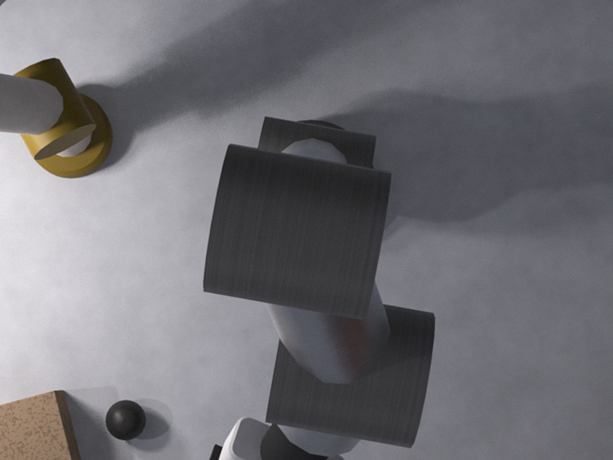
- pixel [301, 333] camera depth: 112.9 cm.
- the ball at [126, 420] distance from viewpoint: 163.2 cm.
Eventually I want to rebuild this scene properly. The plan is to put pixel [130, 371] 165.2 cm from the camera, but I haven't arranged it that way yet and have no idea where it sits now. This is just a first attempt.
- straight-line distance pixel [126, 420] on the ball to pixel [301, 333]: 55 cm.
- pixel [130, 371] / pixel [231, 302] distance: 13.1 cm.
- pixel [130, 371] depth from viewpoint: 167.9 cm.
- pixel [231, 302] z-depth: 168.8 cm.
